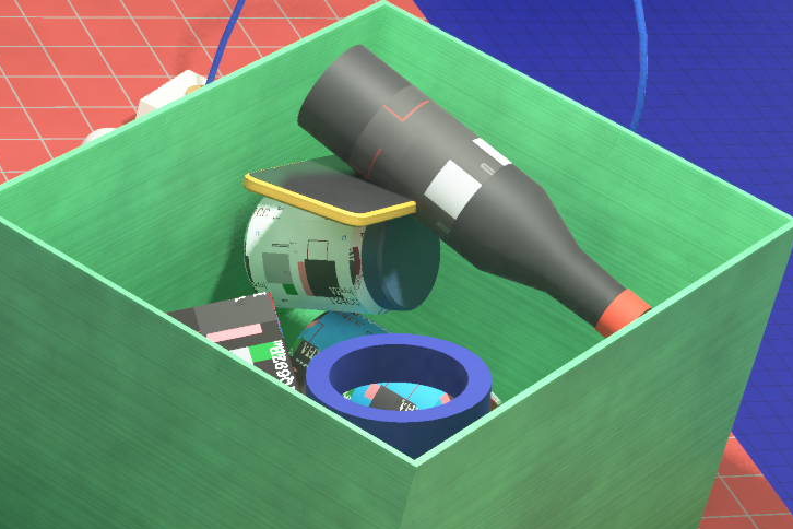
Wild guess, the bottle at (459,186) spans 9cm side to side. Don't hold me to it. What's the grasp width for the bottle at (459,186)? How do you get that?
Depth ≈ 233.8 cm
Opposite edges: (445, 243), (510, 162)
Apparent size = √((510 − 445)² + (243 − 162)²) = 104 px
Focal length ≈ 4070 px
True size = depth × apparent size / focal length = 233.8 × 104 / 4070 = 6.0 cm
